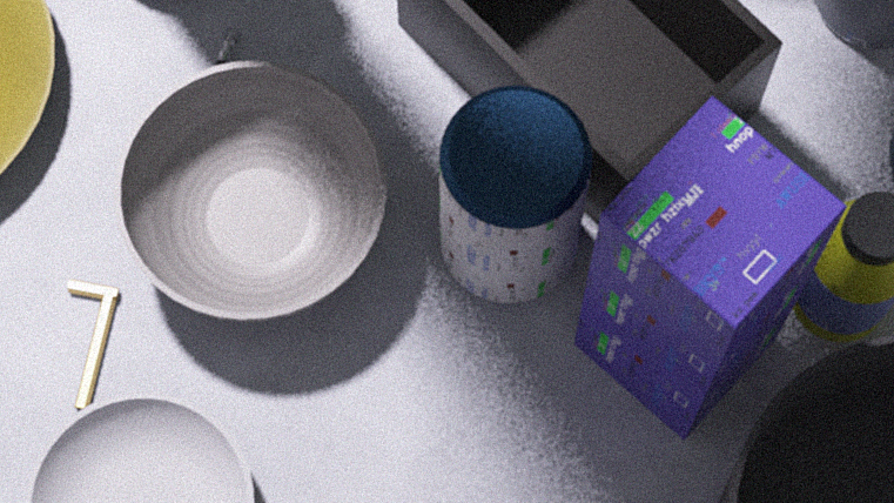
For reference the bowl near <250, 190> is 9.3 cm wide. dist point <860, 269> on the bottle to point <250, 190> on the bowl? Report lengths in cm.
21.8 cm

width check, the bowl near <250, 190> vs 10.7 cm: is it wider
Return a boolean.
False

